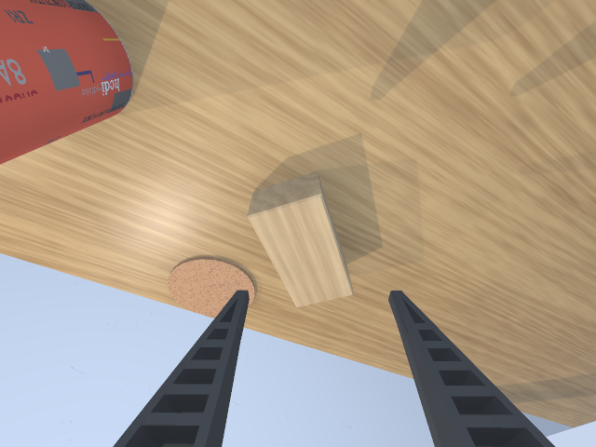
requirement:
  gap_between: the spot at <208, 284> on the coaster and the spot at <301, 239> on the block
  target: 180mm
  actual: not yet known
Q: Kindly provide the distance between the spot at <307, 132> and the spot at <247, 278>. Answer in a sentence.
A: In the real scene, the spot at <307, 132> and the spot at <247, 278> are separated by 154mm, point to point.
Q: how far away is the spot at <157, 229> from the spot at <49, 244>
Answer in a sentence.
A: Between the spot at <49, 244> and the spot at <157, 229>, the distance is 103mm.
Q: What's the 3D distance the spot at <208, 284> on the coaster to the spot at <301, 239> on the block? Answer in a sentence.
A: The 3D distance between the spot at <208, 284> on the coaster and the spot at <301, 239> on the block comes to 131mm.
